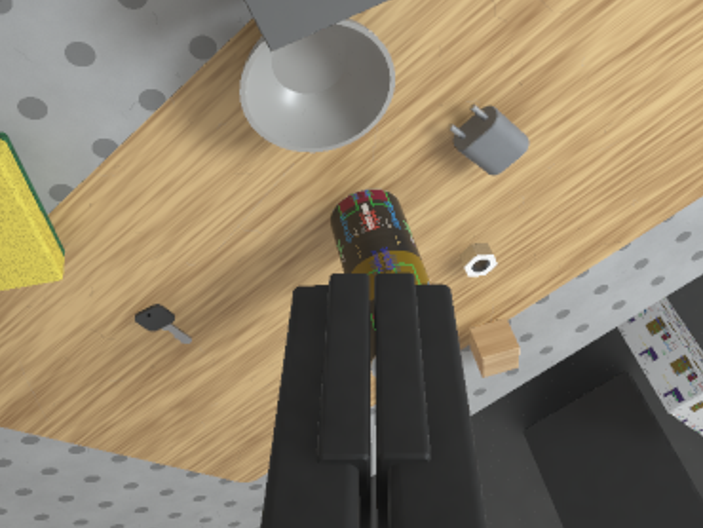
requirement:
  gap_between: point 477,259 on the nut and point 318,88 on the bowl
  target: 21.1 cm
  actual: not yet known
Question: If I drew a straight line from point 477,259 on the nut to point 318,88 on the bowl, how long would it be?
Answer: Approximately 21.3 cm.

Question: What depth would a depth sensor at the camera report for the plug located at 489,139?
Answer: Approximately 43.7 cm.

